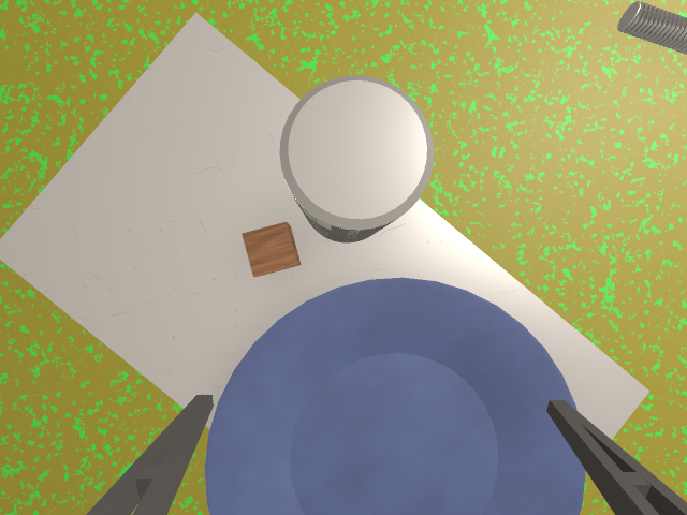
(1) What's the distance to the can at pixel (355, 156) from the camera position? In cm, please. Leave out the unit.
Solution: 15.2
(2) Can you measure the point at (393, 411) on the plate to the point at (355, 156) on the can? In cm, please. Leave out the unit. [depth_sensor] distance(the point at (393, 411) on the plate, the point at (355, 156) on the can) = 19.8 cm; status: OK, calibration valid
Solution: 19.8
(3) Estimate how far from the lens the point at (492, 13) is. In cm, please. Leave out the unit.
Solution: 28.1
